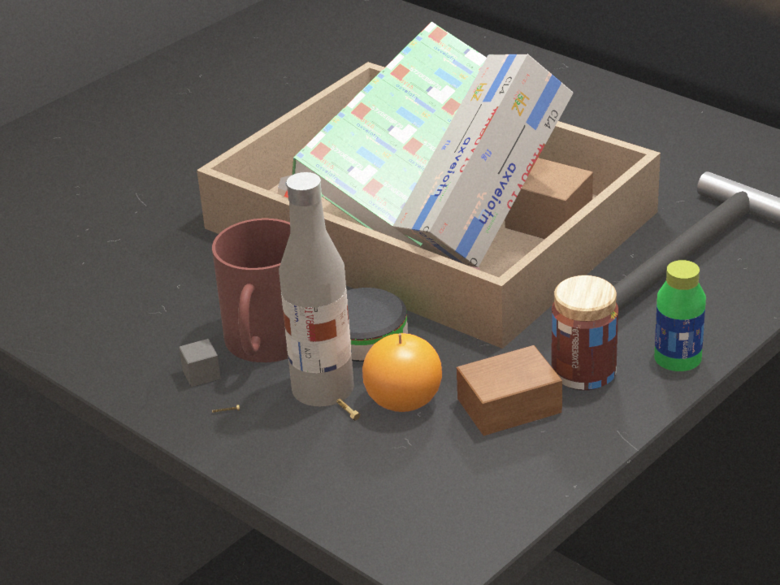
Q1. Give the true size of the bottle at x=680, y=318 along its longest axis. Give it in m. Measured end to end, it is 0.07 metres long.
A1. 0.07 metres.

